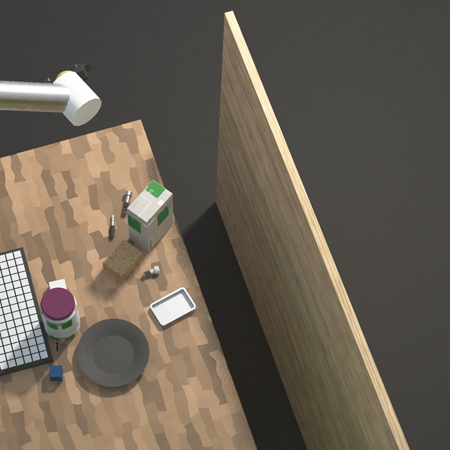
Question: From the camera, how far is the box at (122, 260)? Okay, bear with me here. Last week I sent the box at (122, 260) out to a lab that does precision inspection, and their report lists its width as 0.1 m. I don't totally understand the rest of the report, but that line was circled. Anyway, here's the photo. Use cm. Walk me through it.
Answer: Real span = 10.0 cm (from the question)
Opposite edges: (111, 273), (134, 247)
Span in pixels = √((134 - 111)² + (273 - 247)²) = 35 px
Focal length ≈ 1360 px
Depth = focal length × real span / span in pixels = 1360 × 10.0 / 35 = 388.6 cm
